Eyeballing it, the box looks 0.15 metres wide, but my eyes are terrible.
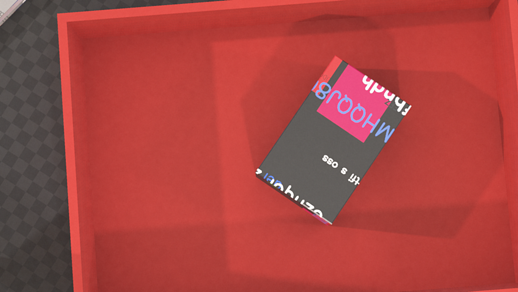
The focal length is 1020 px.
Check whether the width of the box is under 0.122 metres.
Yes
